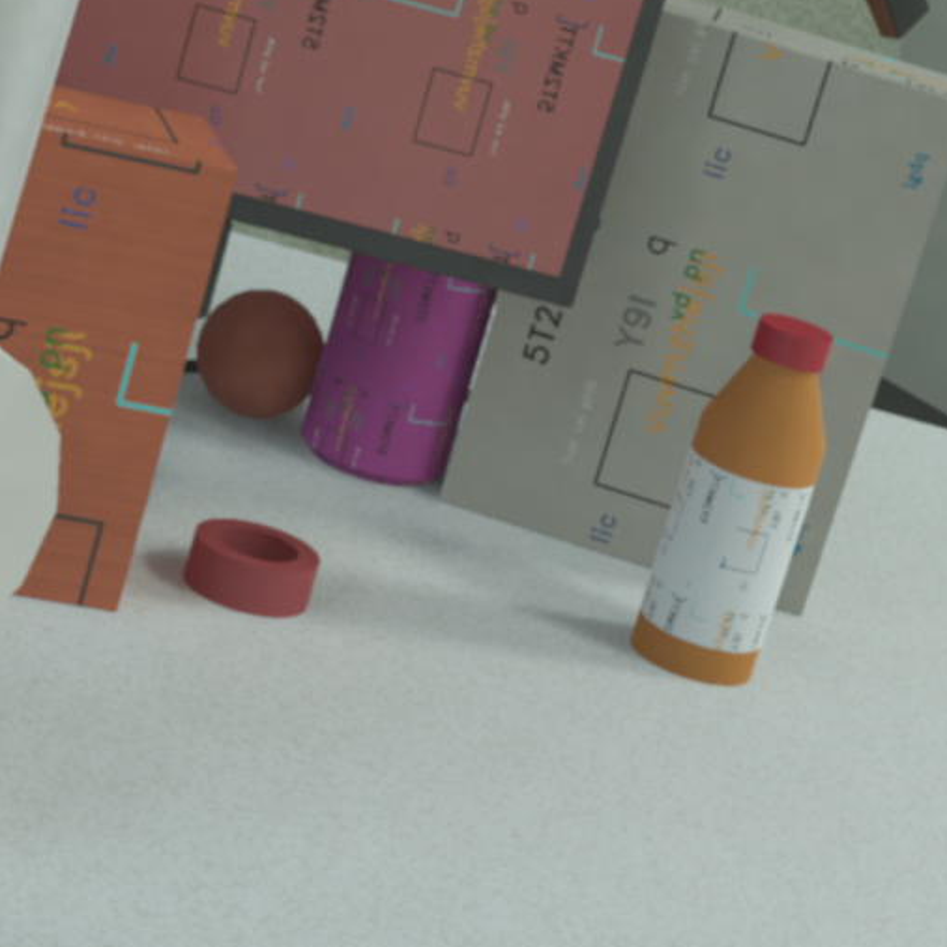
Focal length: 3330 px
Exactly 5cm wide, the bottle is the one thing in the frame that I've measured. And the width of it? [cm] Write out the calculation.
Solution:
Real size = 5.0 cm, as given
So the width is 5.0 cm.
